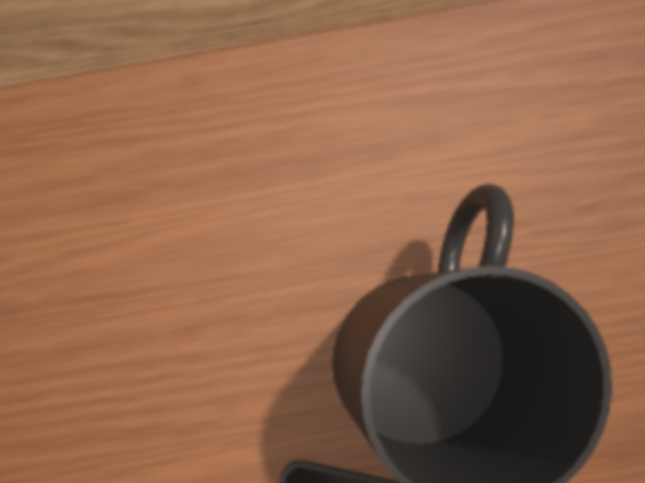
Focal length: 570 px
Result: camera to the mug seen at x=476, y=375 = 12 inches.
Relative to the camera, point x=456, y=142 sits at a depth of 12.6 inches.
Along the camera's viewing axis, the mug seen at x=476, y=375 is 12 inches out.
